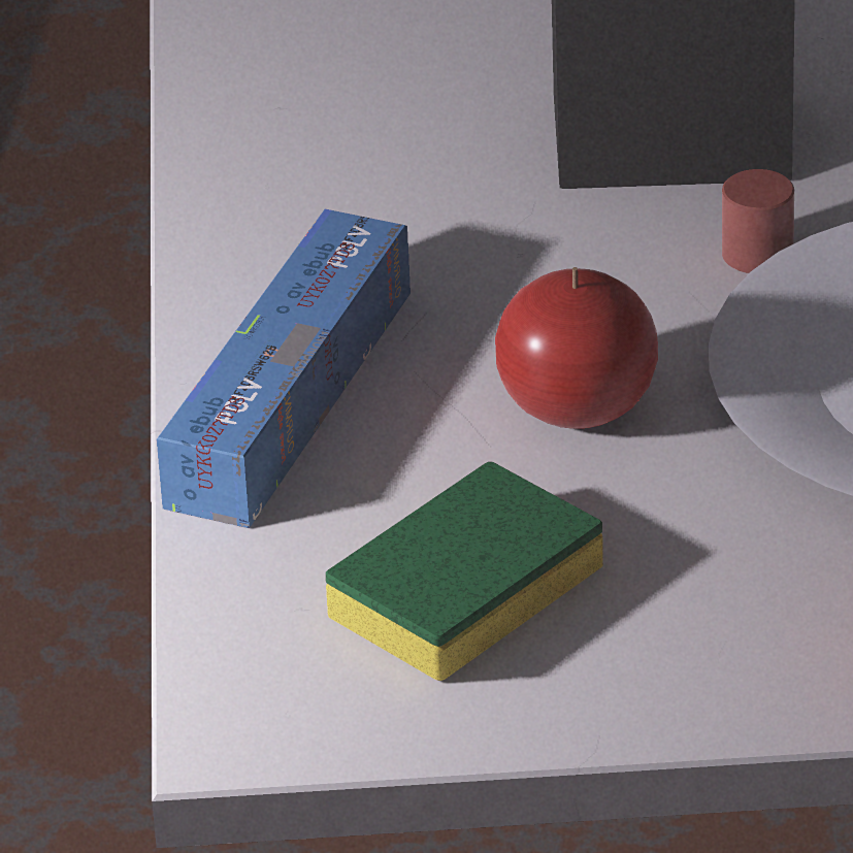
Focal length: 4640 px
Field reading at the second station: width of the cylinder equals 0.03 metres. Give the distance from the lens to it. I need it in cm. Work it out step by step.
True span ≈ 3.0 cm (your figure)
Edge pixels: (722, 221), (793, 221)
Apparent span = 793 - 722 = 71 px
Distance = focal length · true span / apparent span = 4640 · 3.0 / 71 = 196.1 cm
